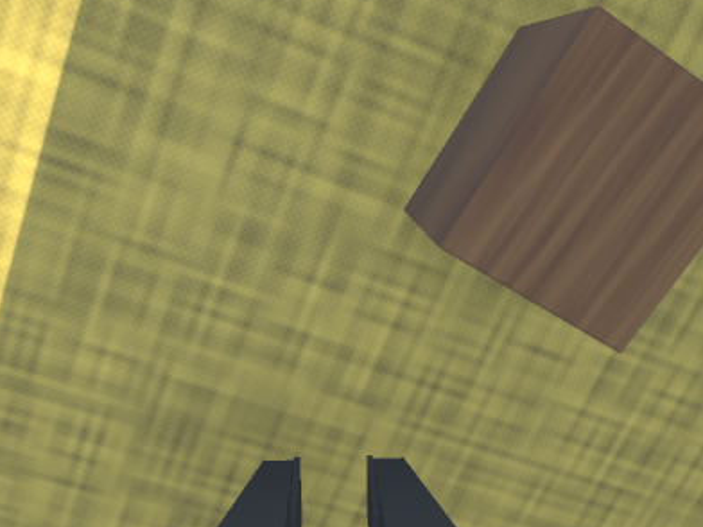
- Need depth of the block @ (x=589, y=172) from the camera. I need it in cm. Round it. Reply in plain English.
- The camera is separated from the block @ (x=589, y=172) by 8 cm.
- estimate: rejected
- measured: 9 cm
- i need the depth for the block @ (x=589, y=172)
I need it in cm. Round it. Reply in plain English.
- In camera coordinates, the block @ (x=589, y=172) has a depth of 9 cm.
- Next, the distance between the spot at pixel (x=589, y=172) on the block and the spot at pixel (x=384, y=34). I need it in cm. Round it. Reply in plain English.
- Going straight from the spot at pixel (x=589, y=172) on the block to the spot at pixel (x=384, y=34) covers 5 cm.
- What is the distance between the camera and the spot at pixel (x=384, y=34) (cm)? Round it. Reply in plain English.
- The camera is separated from the spot at pixel (x=384, y=34) by 11 cm.
